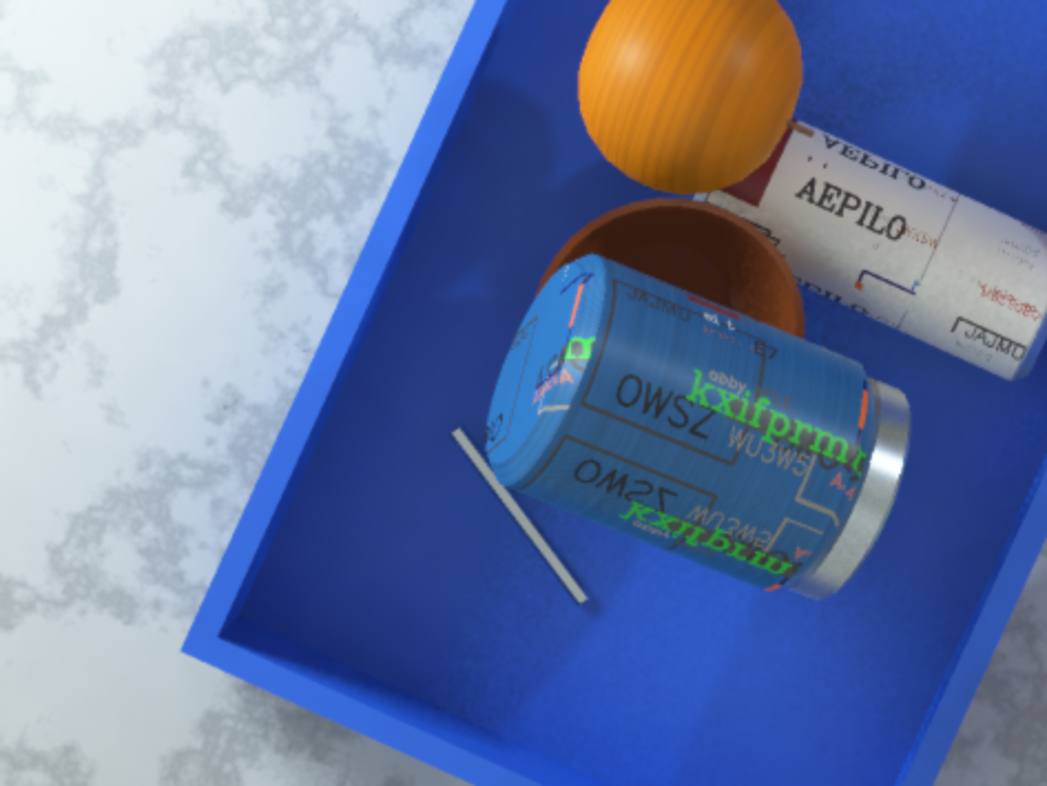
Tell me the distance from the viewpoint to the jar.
2.68m
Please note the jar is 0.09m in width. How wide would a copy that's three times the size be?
0.27m
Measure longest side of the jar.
0.15m
